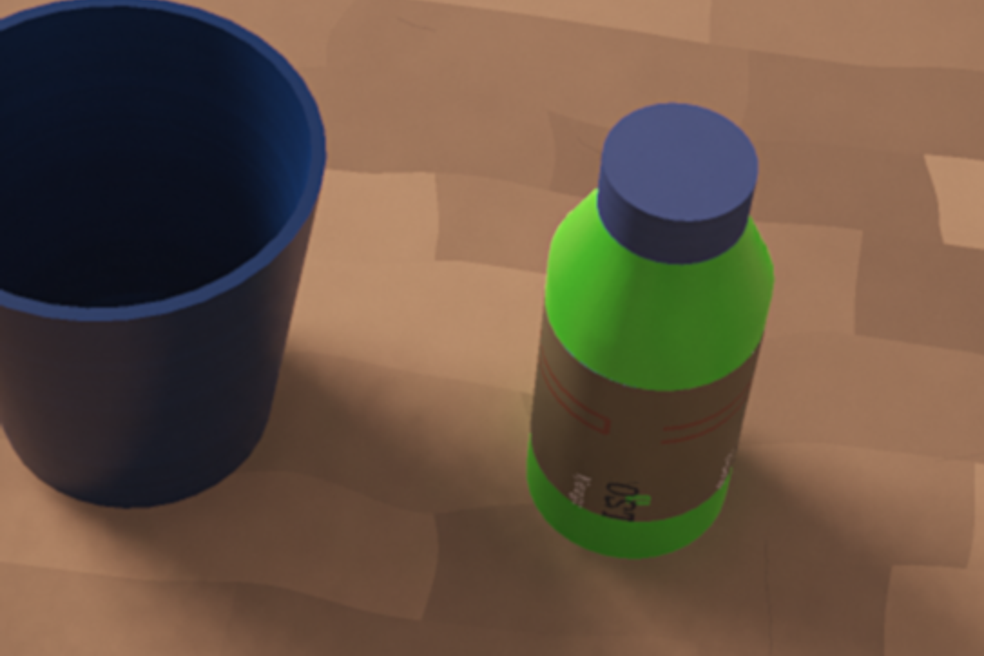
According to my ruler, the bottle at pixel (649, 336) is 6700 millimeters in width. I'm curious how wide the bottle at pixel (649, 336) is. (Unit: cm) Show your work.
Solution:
6700 millimeters can't be right, so I'll go by the picture.
Depth ≈ 47.6 cm
Edges: (543, 317), (759, 344)
Span in the image = √((759 - 543)² + (344 - 317)²) = 218 px
Focal length ≈ 2360 px
Real span = depth · span in the image / focal length = 47.6 · 218 / 2360 = 4.4 cm
